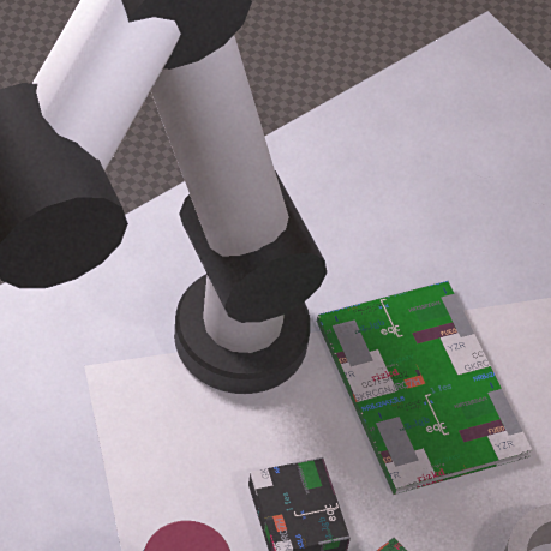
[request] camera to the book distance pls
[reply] 1.88 metres, roughly.
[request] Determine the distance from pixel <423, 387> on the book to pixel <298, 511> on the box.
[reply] About 0.19 metres apart.
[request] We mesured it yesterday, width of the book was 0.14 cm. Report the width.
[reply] It looks closer to 0.14 metres, so I'd double-check that 0.14 cm.
